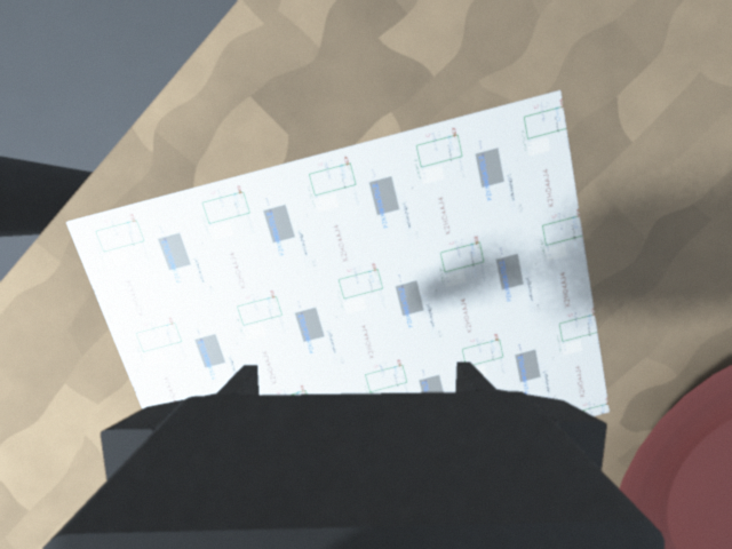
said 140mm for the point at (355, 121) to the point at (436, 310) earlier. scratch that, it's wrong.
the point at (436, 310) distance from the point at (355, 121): 123mm
